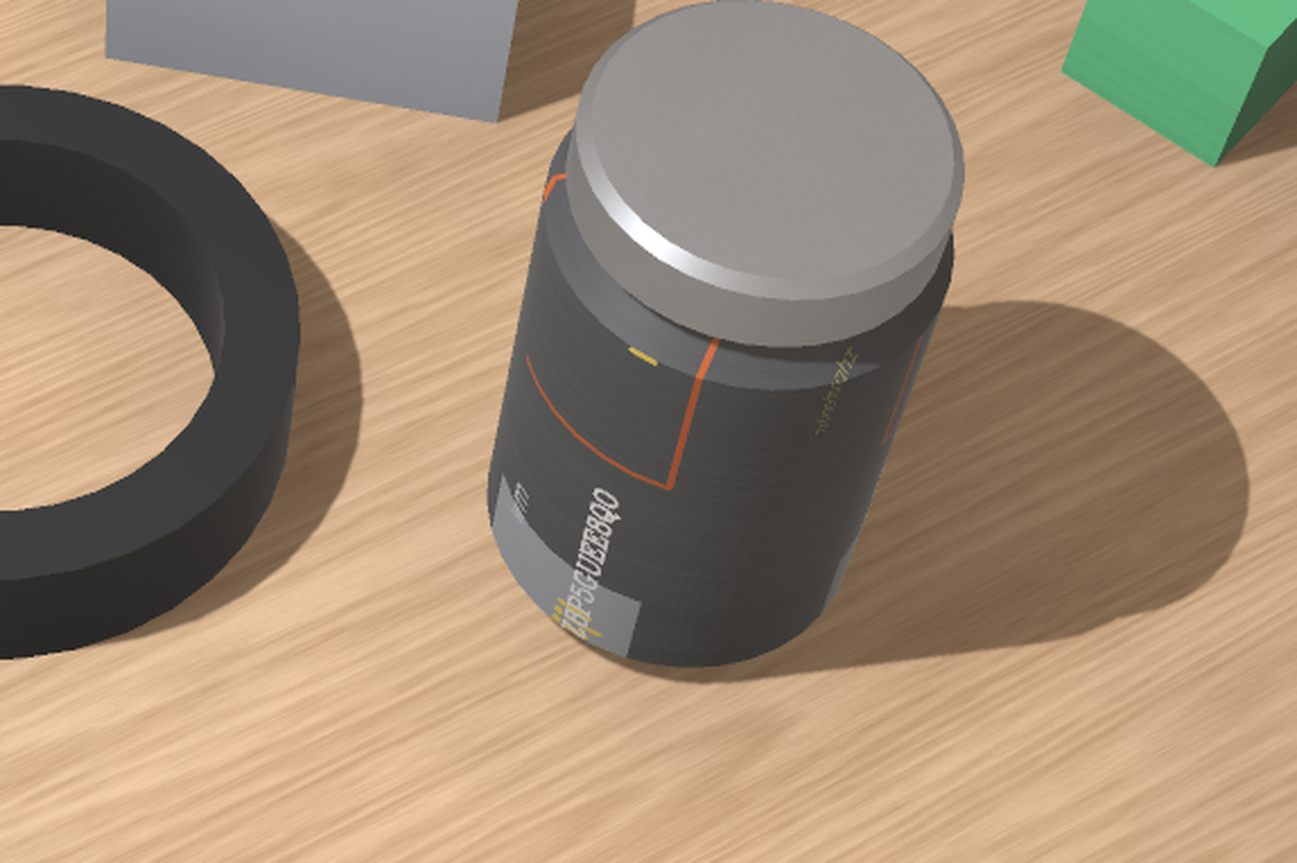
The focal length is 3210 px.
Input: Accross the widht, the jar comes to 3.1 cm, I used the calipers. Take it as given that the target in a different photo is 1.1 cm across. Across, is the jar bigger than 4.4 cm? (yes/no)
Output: No
